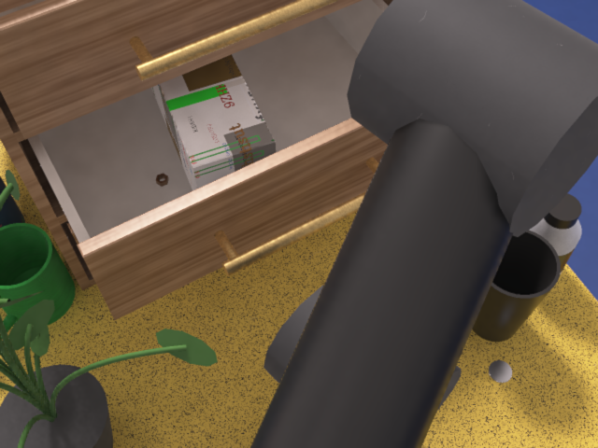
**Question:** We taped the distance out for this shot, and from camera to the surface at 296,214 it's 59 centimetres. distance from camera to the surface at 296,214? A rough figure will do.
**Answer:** Based on your figure, 59 centimetres.

